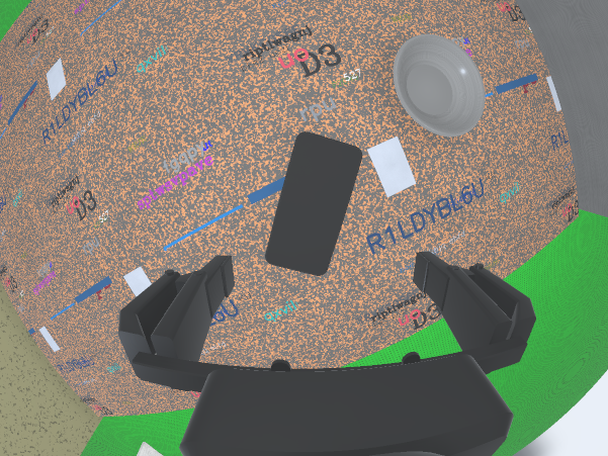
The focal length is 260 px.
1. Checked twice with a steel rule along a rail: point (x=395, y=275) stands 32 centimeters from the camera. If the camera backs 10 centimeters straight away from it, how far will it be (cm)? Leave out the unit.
42
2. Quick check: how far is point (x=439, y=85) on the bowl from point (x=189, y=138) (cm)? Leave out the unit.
30.2
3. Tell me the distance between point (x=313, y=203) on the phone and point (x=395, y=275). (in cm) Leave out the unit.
14.1
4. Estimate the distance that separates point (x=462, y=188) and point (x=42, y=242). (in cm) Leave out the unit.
65.1
